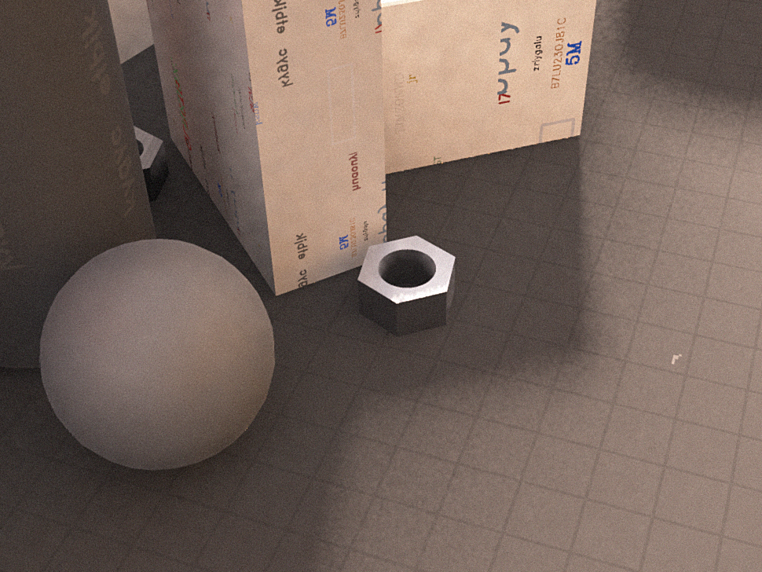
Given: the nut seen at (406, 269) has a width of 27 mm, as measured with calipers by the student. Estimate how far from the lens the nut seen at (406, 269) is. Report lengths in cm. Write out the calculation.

Actual size: about 2.7 cm (your figure)
Edges: (358, 286), (454, 286)
Size in the image = 454 - 358 = 96 px
Focal length: about 1120 px
Depth = focal length * actual size / size in the image = 1120 * 2.7 / 96 = 31.5 cm
